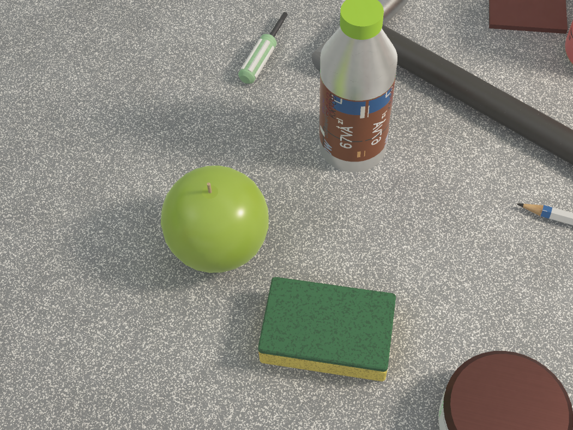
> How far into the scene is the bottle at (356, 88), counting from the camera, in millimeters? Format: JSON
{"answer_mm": 623}
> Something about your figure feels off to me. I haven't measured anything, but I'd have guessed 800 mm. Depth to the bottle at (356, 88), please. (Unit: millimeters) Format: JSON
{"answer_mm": 623}
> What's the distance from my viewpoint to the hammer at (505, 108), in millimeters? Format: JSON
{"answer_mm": 714}
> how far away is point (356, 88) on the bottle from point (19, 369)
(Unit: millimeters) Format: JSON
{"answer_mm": 320}
